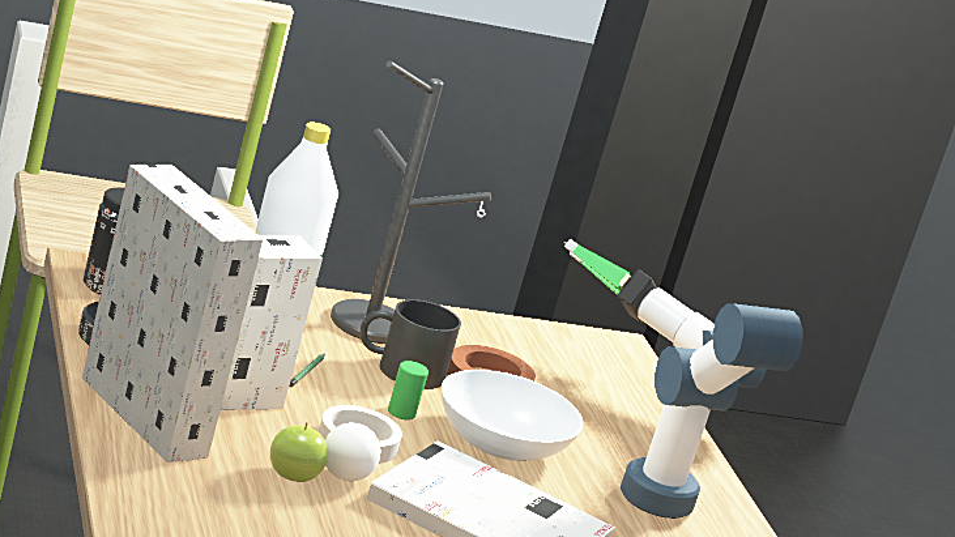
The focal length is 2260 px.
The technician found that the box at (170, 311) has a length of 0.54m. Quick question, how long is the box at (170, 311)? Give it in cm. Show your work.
Real size = 54.0 cm, as given
No estimate is needed, so the answer is 54.0 cm.
